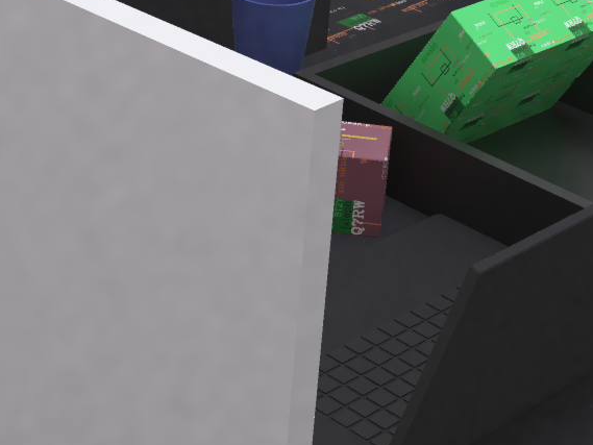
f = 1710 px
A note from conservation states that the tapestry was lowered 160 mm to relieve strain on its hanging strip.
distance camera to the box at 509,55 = 1499 mm
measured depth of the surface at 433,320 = 1330 mm
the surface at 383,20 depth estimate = 3772 mm
